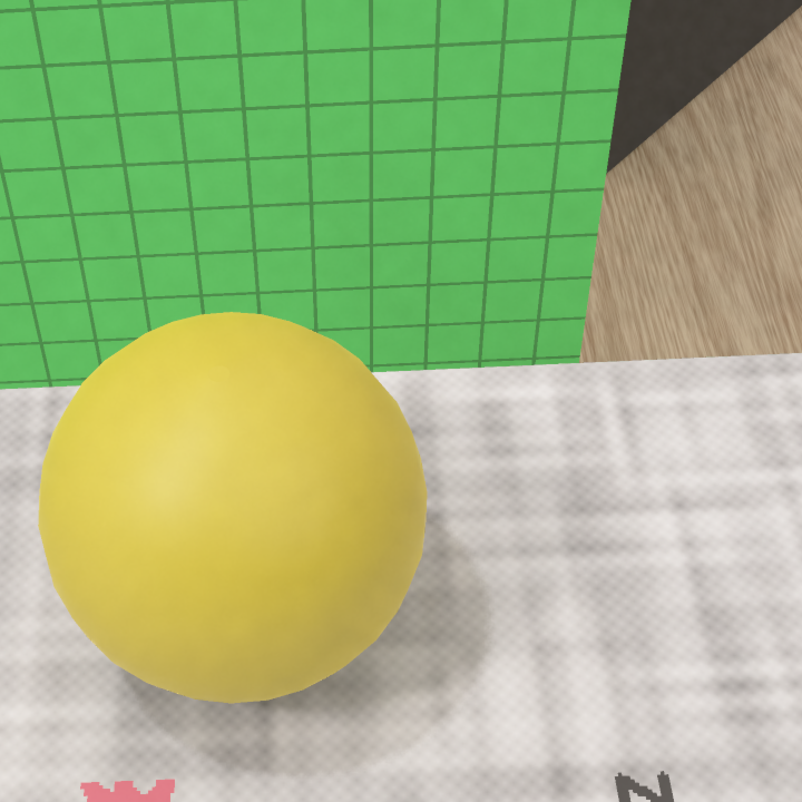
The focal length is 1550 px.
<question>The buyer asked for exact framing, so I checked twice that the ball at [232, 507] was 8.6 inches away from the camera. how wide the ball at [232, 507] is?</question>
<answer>2.3 inches</answer>
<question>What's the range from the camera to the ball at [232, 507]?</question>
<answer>You said it's 8.6 inches.</answer>
